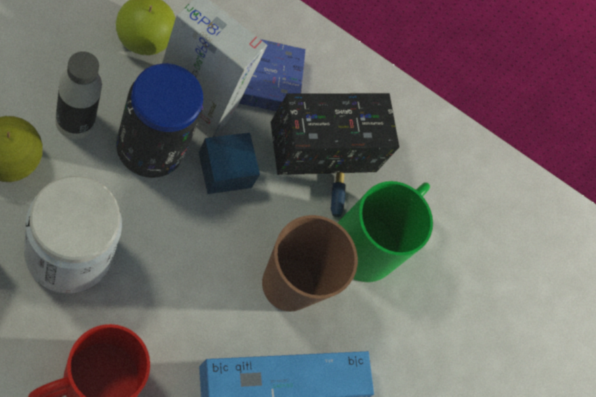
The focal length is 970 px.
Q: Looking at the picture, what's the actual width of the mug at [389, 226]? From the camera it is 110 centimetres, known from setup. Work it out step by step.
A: Distance = 110.0 cm (given)
Edge pixels: (351, 239), (432, 216)
Span in pixels = sqrt((432 - 351)**2 + (239 - 216)**2) = 84 px
True span = distance * span in pixels / focal length = 110.0 * 84 / 970 = 9.5 cm
